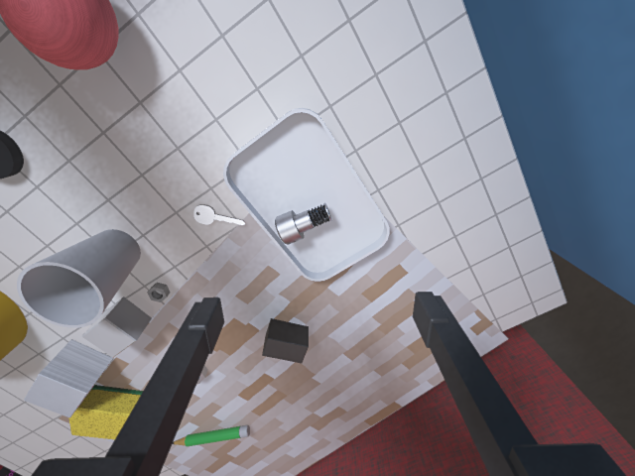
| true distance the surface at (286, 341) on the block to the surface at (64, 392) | 0.26m |
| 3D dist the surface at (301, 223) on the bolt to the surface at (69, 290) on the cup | 0.23m |
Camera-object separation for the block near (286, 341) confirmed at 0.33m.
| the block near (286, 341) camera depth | 0.33m |
